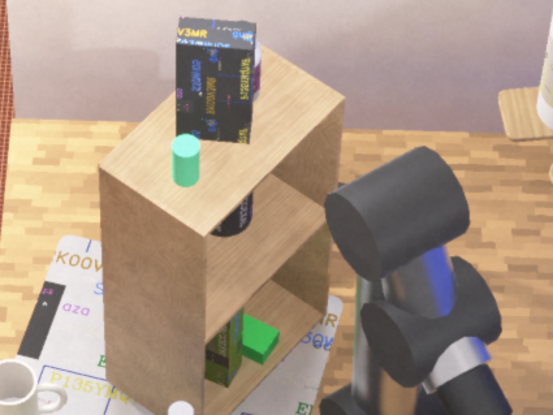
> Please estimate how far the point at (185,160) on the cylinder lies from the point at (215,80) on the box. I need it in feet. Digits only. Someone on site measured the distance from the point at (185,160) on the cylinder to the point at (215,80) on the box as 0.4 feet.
0.4
